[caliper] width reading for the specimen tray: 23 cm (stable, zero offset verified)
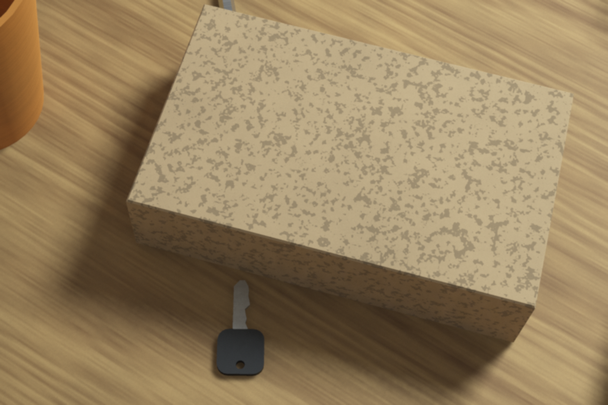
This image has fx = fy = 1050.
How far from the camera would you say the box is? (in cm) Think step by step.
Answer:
Physical size ≈ 11.8 cm
Opposite edges: (321, 291), (381, 47)
Apparent size = √((381 - 321)² + (291 - 47)²) = 251 px
Distance = focal length · physical size / apparent size = 1050 · 11.8 / 251 = 49.4 cm
